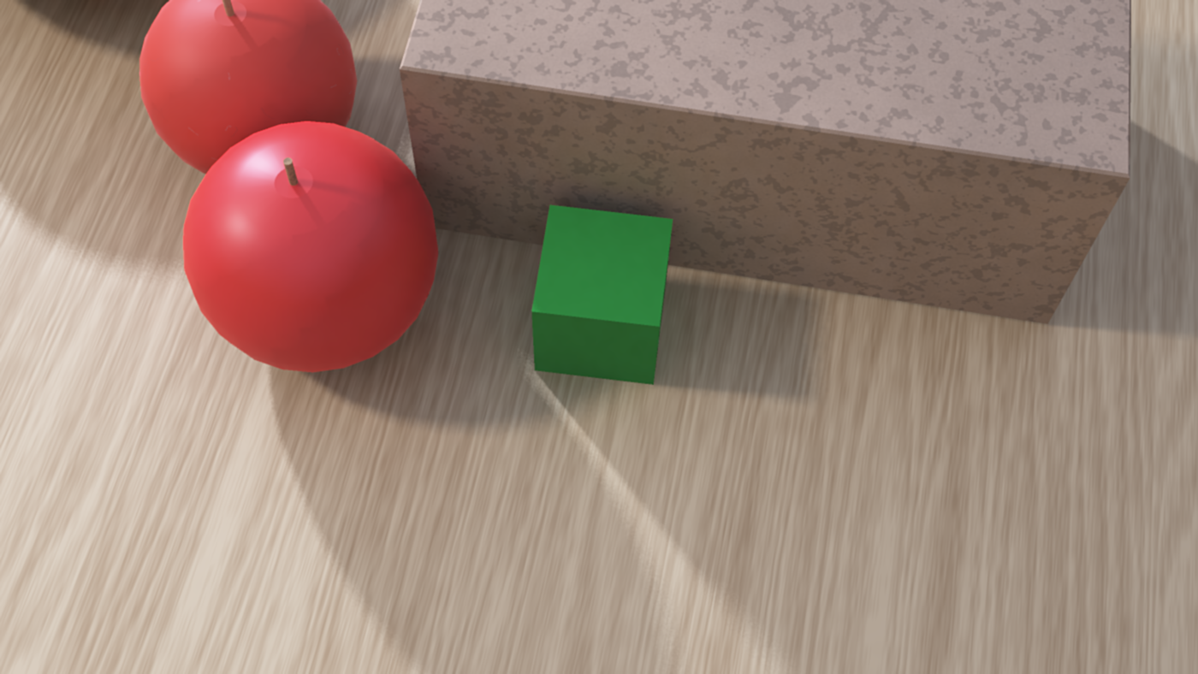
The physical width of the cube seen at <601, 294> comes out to 0.038 m.
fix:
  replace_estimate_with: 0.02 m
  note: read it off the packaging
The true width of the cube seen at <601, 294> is 0.02 m.
